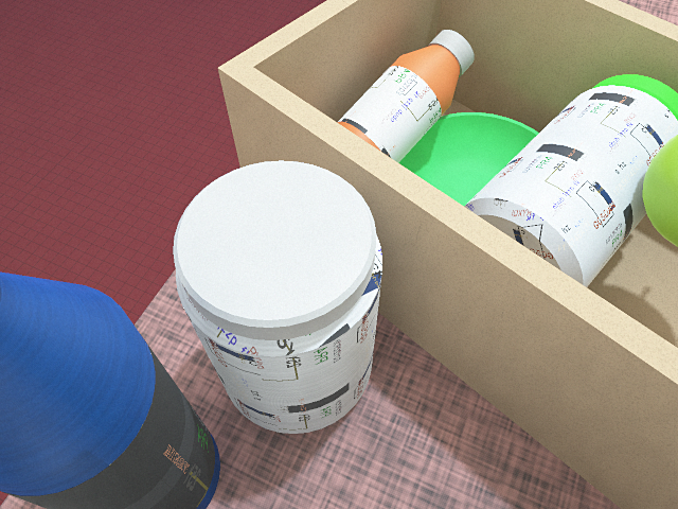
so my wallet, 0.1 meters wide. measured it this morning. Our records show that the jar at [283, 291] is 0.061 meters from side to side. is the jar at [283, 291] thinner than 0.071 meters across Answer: yes
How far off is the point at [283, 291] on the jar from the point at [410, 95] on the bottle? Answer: 0.14 meters
